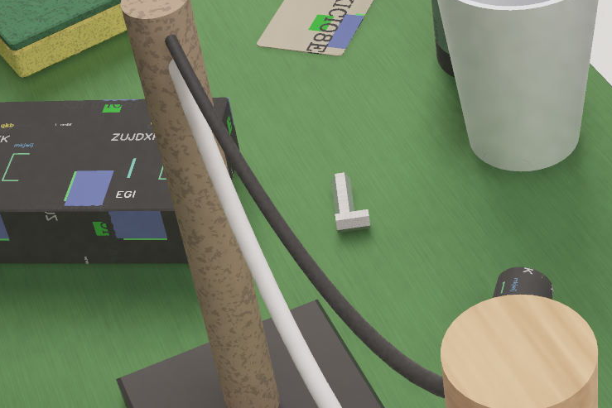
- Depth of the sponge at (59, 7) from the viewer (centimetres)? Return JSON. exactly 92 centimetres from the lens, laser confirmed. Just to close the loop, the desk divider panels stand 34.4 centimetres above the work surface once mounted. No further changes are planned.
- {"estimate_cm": 92}
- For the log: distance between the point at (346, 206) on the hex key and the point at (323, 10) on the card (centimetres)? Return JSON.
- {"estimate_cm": 19.7}
